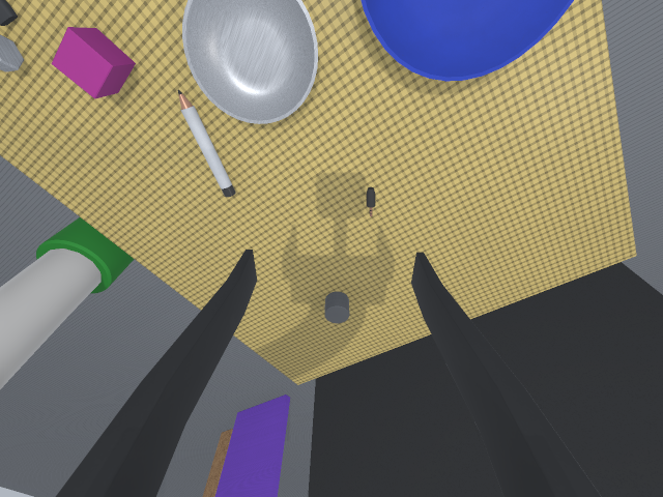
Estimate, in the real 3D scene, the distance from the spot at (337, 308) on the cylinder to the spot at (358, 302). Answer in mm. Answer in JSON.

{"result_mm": 49}

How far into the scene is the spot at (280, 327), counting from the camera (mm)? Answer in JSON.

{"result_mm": 483}

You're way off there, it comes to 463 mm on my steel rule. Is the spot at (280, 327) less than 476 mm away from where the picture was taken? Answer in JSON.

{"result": true}

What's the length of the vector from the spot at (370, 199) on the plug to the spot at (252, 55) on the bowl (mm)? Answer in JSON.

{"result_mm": 171}

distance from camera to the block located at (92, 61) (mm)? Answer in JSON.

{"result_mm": 237}

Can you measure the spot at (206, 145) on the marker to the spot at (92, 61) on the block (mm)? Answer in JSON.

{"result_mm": 99}

